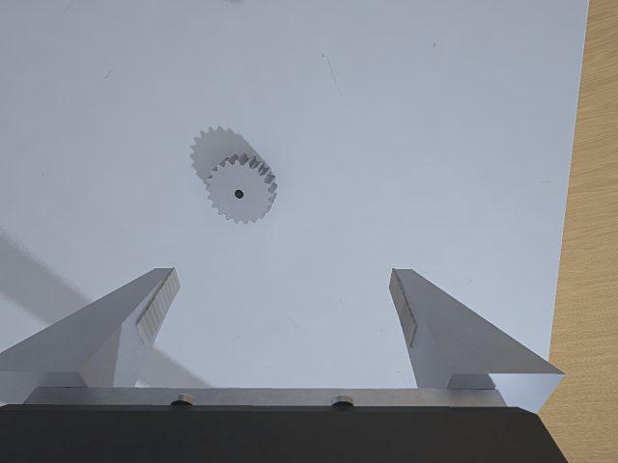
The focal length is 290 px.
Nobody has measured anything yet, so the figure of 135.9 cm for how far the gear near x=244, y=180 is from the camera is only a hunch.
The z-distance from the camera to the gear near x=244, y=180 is 18.6 cm.
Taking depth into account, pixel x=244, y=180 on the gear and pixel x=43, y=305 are 26.3 cm apart.
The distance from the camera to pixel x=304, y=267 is 23.5 cm.
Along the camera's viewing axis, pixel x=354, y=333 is 26.5 cm out.
